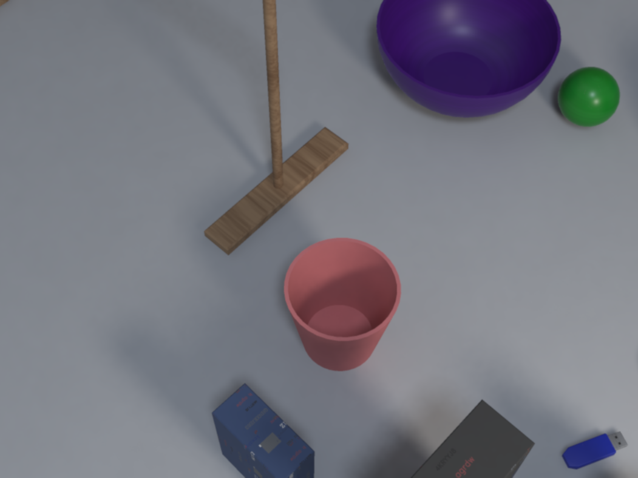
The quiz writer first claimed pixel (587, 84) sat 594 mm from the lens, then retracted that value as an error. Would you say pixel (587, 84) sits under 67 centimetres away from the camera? No.
